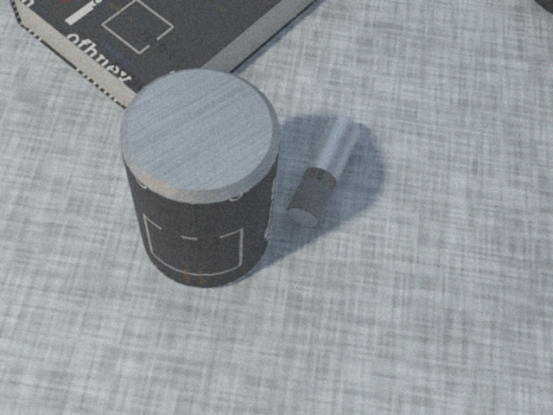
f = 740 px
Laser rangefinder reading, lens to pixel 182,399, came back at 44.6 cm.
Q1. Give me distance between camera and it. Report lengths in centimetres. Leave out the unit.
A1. 44.6

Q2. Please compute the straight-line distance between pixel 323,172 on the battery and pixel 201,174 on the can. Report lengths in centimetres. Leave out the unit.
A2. 14.3

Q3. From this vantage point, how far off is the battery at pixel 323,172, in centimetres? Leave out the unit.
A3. 49.8

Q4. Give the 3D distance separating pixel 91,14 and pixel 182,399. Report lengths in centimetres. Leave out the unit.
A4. 28

